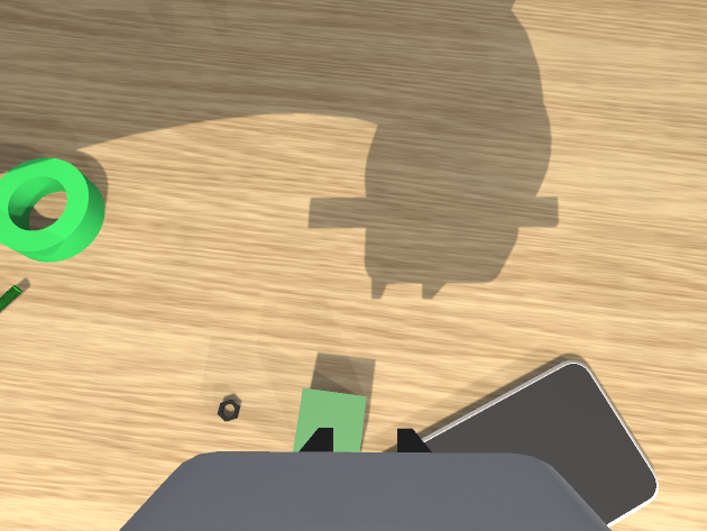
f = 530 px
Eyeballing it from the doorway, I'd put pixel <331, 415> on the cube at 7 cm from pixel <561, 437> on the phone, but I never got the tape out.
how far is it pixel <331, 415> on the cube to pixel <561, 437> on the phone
About 11 cm
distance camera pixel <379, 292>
About 29 cm
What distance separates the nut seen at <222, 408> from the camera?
About 27 cm
